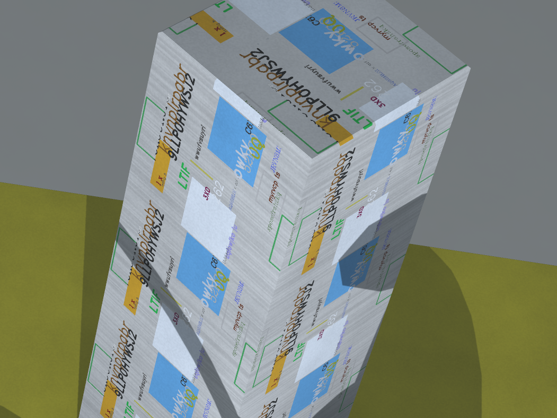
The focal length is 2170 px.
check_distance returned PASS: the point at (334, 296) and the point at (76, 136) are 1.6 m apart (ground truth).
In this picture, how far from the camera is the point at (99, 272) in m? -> 1.174
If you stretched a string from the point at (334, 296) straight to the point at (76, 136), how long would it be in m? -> 1.6
